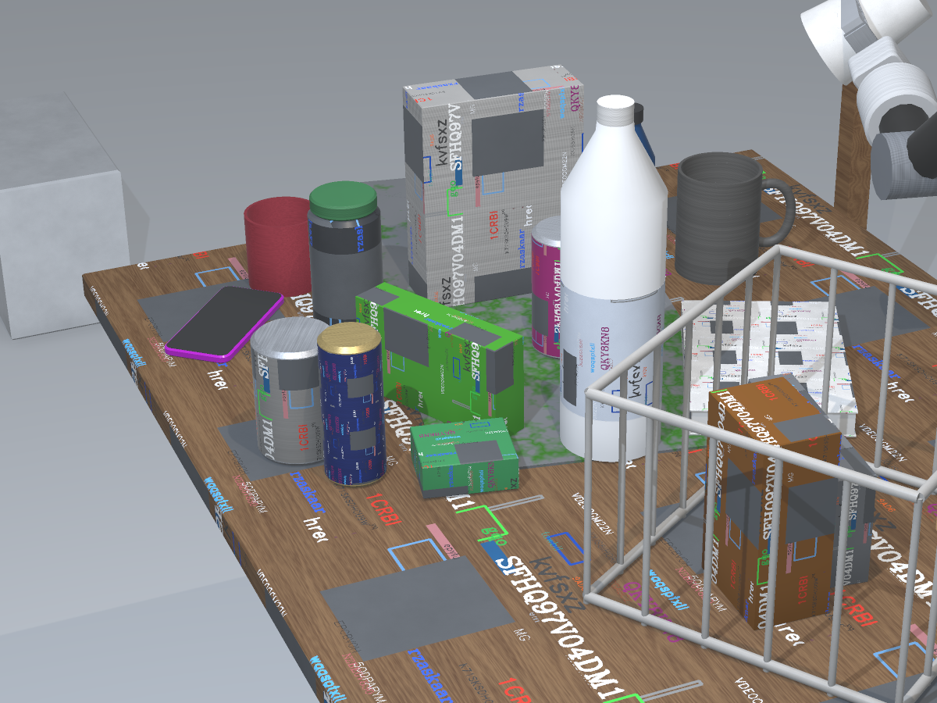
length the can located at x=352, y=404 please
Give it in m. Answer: 0.14 meters
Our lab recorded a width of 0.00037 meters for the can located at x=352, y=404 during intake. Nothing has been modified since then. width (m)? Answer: About 0.05 meters, going by the photo. Is 0.00037 meters a typo?
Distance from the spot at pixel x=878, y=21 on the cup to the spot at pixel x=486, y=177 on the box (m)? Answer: 0.42 meters
